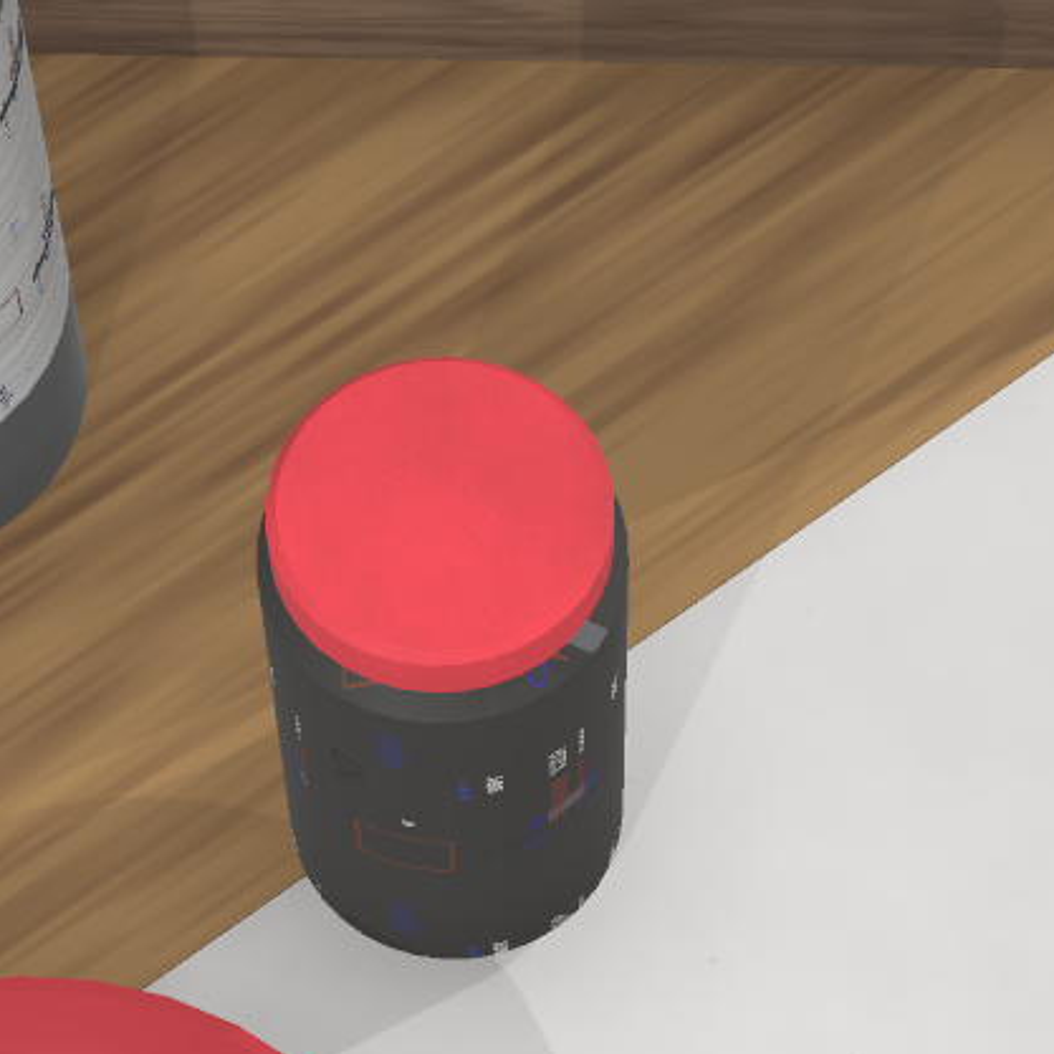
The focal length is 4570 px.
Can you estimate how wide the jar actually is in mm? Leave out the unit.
66
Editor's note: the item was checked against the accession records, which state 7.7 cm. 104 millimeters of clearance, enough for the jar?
Yes.
